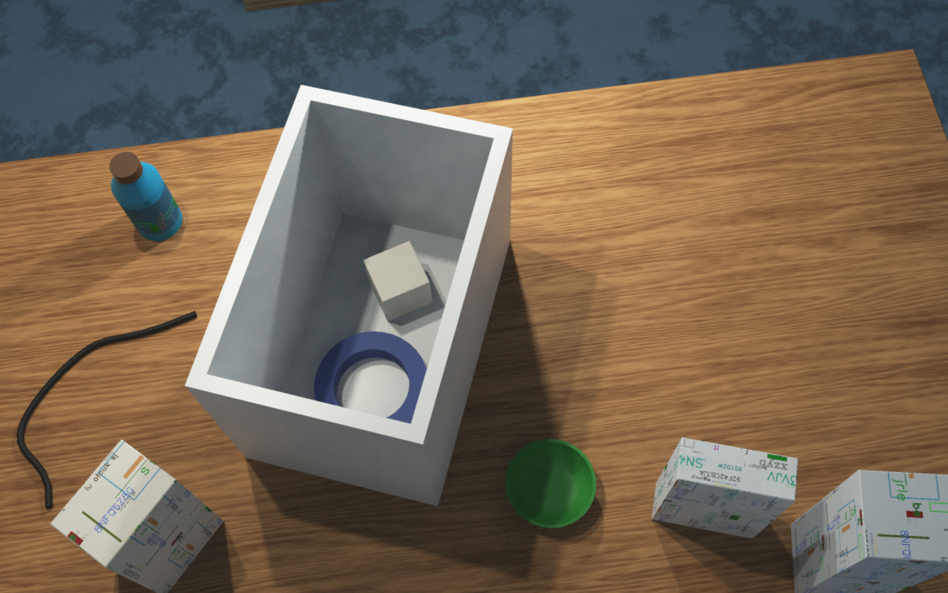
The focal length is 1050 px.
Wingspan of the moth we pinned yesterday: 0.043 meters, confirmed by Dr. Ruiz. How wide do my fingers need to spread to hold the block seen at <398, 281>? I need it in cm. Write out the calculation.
Distance from the camera ≈ 106.0 cm
Opposite edges: (374, 291), (423, 270)
Apparent size = √((423 - 374)² + (291 - 270)²) = 53 px
Actual size = distance from the camera · apparent size / focal length = 106.0 · 53 / 1050 = 5.4 cm
